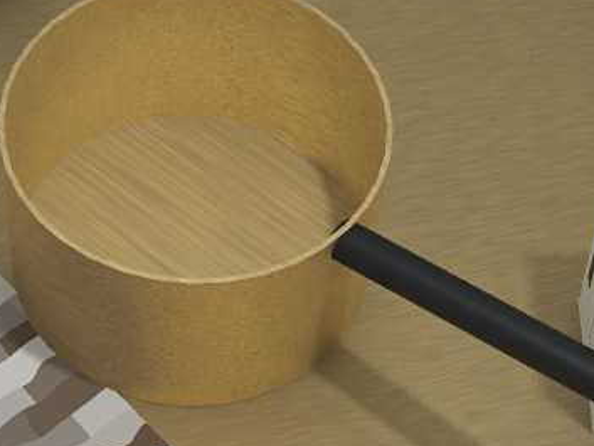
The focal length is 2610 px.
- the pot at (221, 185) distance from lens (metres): 1.4
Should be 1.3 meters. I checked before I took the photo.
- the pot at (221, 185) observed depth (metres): 1.3
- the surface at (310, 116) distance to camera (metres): 1.3
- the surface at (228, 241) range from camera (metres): 1.3
